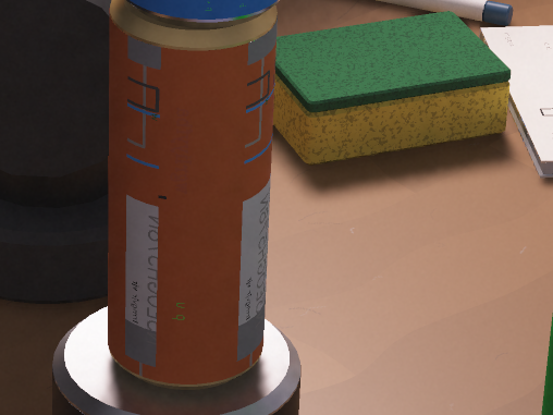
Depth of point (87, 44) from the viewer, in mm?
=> 1093 mm
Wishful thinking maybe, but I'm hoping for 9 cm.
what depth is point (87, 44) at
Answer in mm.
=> 1093 mm
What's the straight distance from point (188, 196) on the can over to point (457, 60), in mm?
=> 434 mm
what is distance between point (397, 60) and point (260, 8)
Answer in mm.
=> 439 mm
